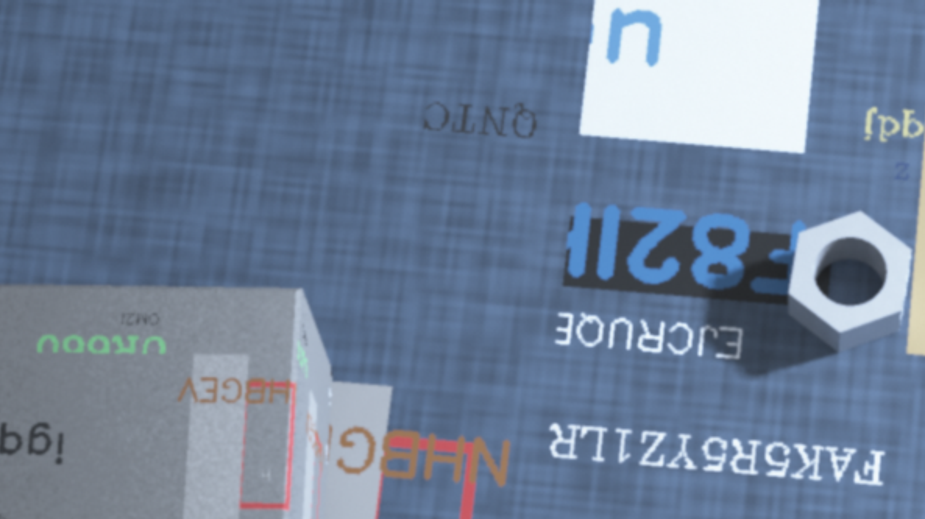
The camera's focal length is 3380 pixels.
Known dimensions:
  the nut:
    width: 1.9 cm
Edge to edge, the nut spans 1.9 cm.
